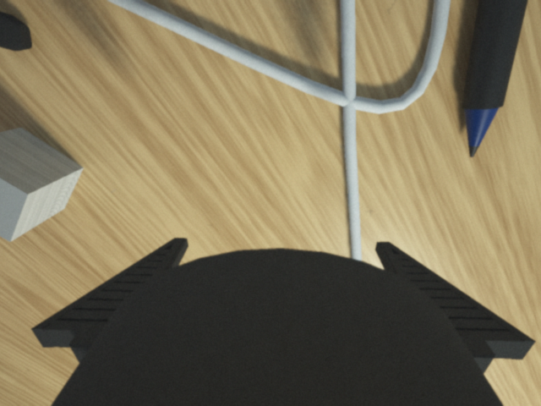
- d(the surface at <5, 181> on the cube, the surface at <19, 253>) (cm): 10.3
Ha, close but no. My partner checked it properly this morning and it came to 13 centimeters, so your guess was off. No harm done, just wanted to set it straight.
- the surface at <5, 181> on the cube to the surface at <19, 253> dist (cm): 13
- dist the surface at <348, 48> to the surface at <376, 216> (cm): 11.3
